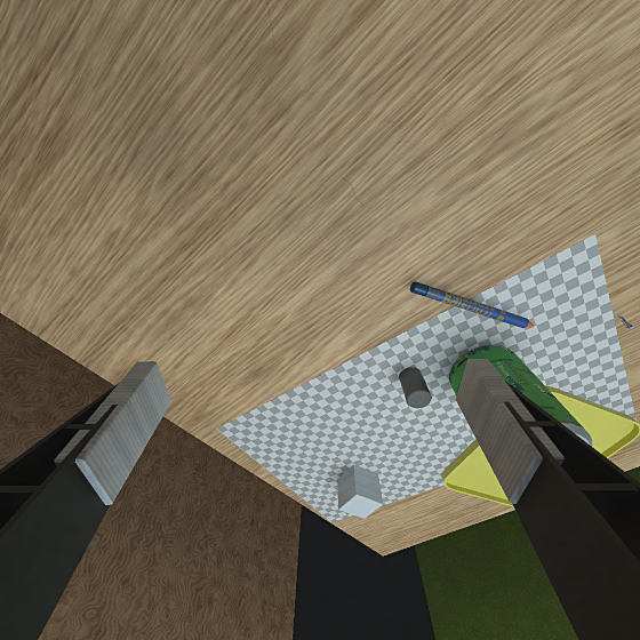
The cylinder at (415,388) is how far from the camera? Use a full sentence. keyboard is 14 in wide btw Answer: Along the camera's viewing axis, the cylinder at (415,388) is 11.9 in out.
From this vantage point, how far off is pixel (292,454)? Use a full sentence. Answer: Seen from the camera, pixel (292,454) lies at a depth of 16.2 in.
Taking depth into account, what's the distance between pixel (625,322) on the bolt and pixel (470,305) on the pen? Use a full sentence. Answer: The Euclidean distance from pixel (625,322) on the bolt to pixel (470,305) on the pen measures 6.4 in.
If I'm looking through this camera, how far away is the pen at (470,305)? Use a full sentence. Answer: The distance between the lens and the pen at (470,305) is 11 in.
